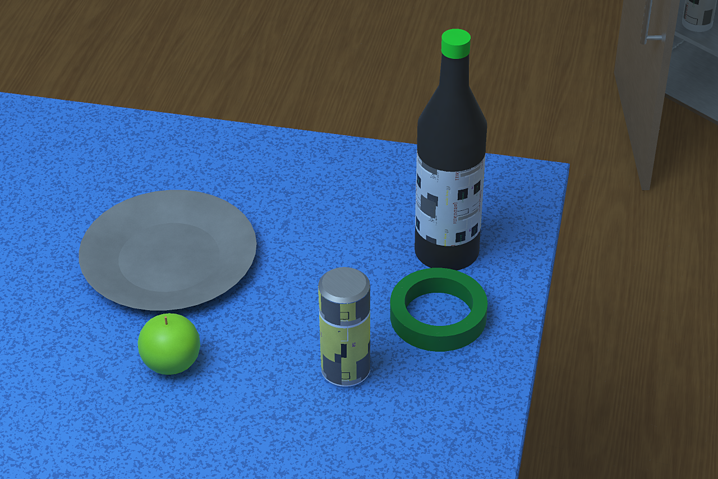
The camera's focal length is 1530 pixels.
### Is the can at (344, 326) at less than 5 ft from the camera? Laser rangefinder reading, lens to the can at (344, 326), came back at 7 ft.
no

